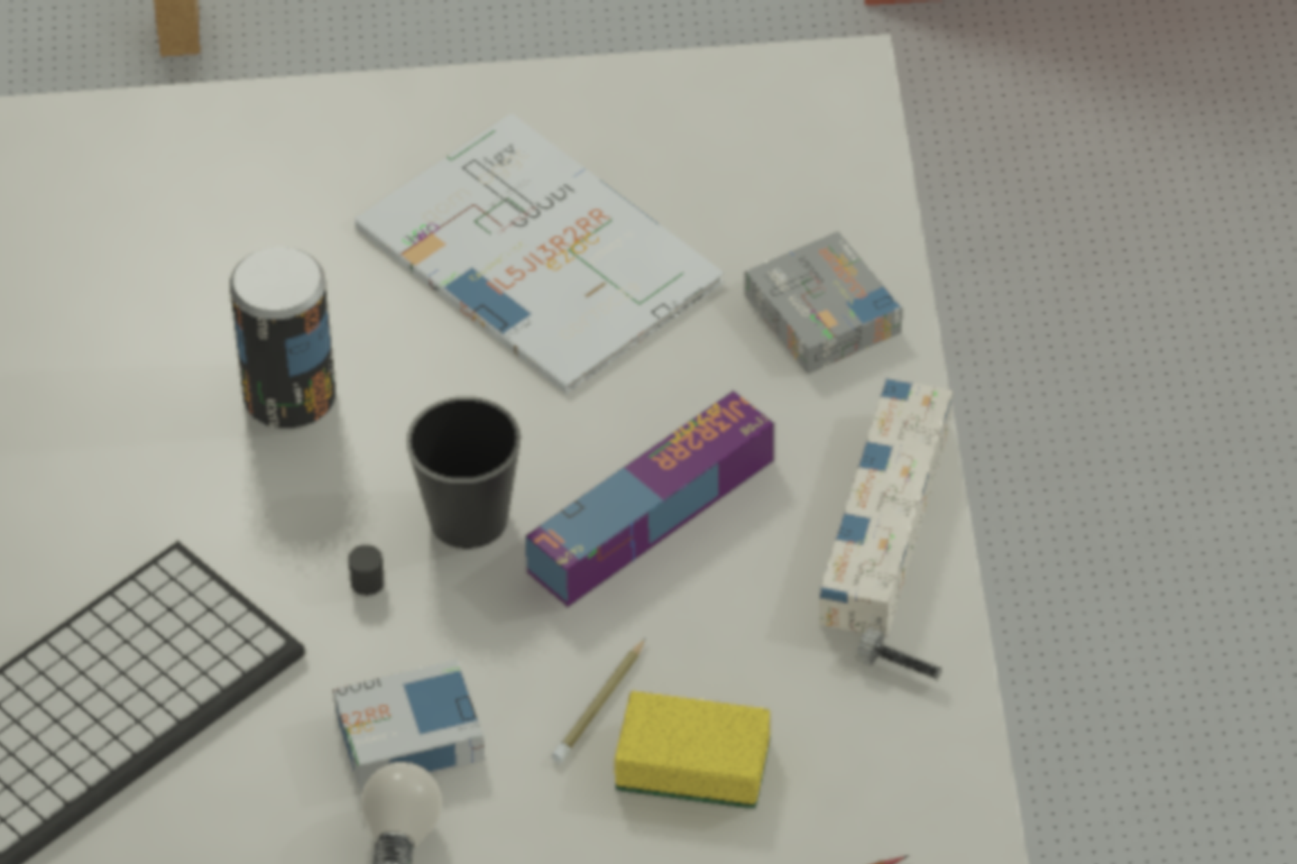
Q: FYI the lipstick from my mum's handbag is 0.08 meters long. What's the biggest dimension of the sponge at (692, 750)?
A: The overall length of the sponge at (692, 750) works out to 0.1 meters.
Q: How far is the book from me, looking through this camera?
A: Measured from the camera, the book is 3.33 meters away.
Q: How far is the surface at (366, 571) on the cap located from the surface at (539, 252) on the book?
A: Straight-line distance, the surface at (366, 571) on the cap to the surface at (539, 252) on the book: 0.33 meters.
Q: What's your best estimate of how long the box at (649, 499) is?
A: The span of the box at (649, 499) along its longest direction is 0.2 meters.
